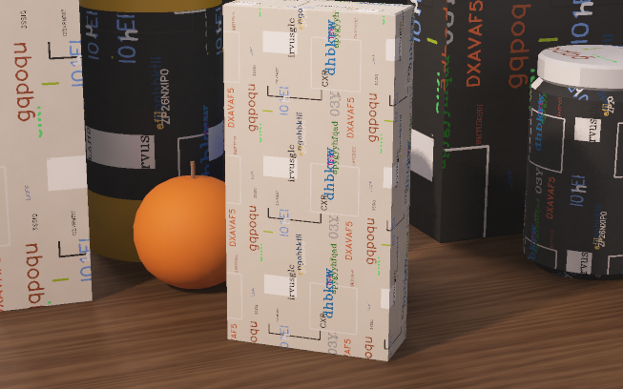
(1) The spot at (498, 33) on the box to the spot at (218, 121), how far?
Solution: Roughly 186 mm in a straight line.
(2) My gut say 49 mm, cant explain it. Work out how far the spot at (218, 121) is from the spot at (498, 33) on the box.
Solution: It comes to 186 mm.
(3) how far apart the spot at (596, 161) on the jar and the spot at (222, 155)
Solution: Approximately 236 mm.
